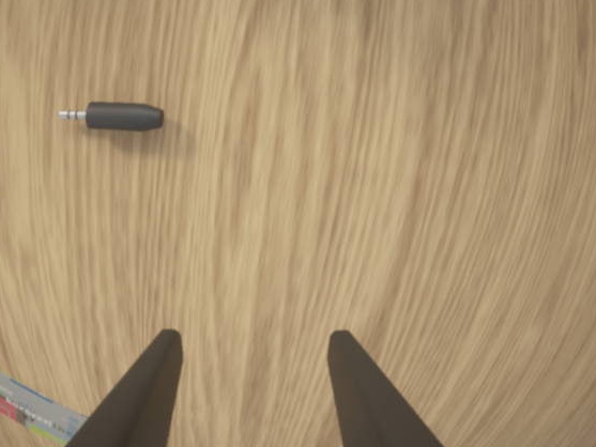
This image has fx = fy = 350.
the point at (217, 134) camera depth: 0.122 metres
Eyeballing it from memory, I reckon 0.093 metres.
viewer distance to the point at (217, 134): 0.122 metres
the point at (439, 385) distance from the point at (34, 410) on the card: 0.26 metres
